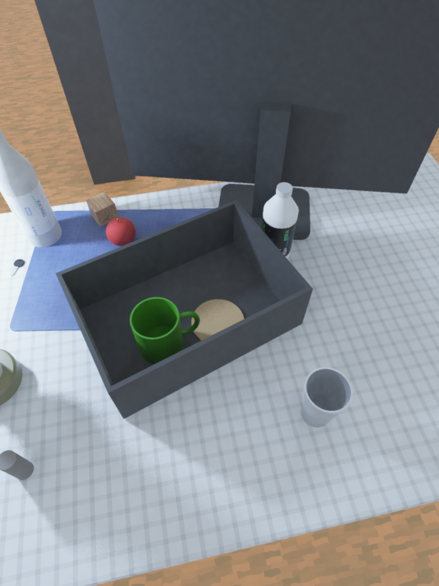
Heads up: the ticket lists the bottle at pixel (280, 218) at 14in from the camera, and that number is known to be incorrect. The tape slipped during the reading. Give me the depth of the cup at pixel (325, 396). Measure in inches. 27.8in
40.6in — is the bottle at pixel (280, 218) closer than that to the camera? Yes
